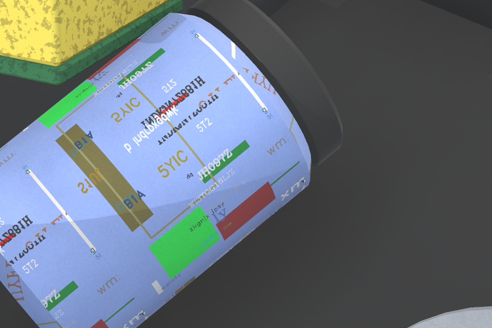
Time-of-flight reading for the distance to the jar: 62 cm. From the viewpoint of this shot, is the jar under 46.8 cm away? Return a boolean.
false
